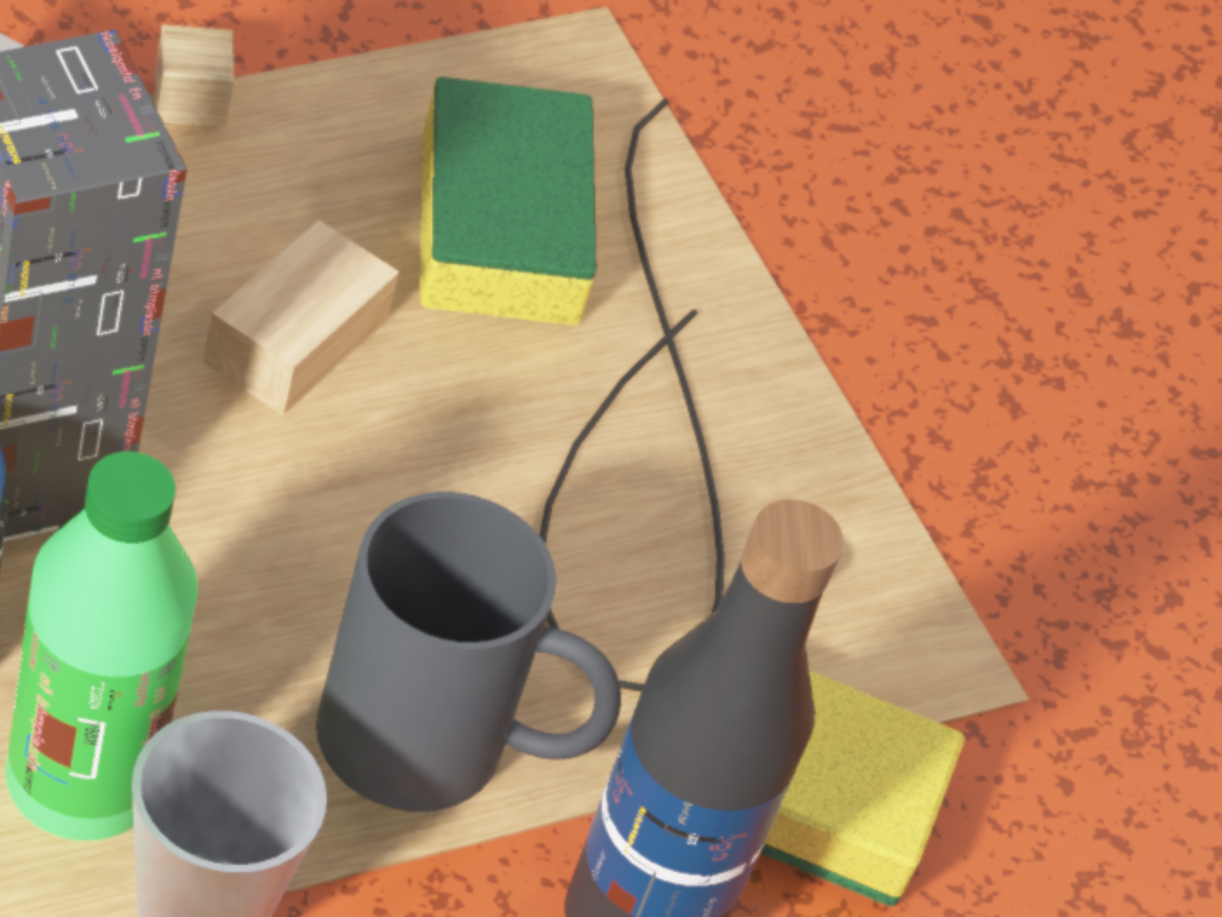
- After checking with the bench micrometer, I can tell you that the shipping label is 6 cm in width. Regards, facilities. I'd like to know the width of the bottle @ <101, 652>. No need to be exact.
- Close to 6 cm.
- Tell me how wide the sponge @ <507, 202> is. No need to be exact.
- Maybe 7 cm.
